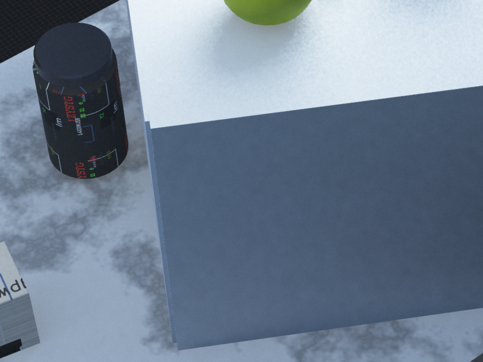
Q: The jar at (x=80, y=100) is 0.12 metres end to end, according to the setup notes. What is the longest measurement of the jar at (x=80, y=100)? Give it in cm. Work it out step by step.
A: Actual size = 12.0 cm (given)
No estimate is needed, so the answer is 12.0 cm.
